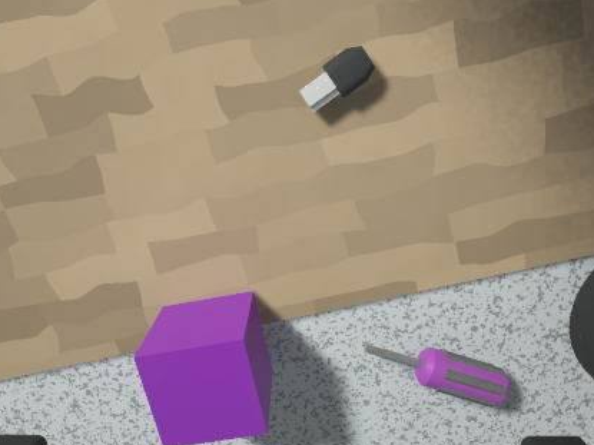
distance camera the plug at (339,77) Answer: 0.229 meters
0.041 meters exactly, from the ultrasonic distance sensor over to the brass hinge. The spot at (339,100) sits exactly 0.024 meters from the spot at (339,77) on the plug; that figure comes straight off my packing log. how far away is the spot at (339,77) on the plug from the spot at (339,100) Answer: 0.024 meters
